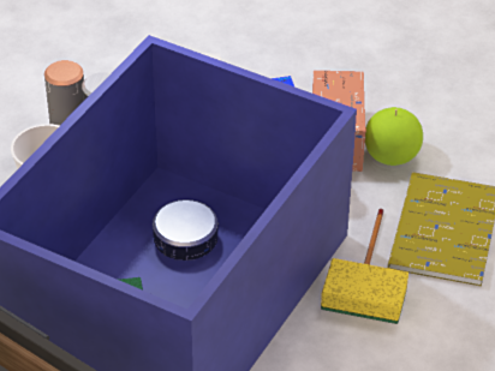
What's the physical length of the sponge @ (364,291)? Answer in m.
~0.1m

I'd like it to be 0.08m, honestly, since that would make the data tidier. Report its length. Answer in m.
~0.1m

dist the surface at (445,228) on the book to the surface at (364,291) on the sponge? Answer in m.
~0.18m

